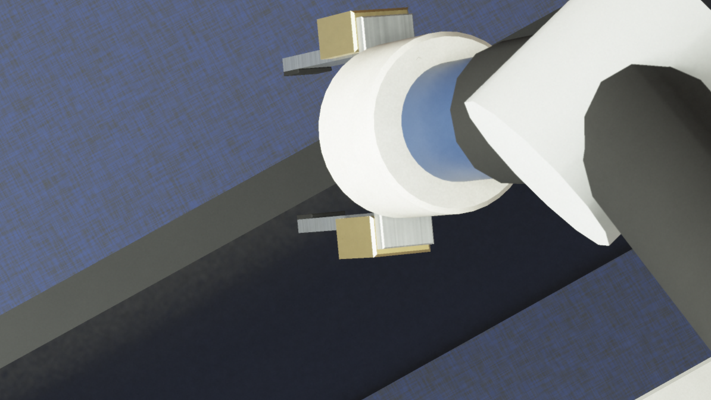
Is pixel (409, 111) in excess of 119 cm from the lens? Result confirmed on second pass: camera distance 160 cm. yes
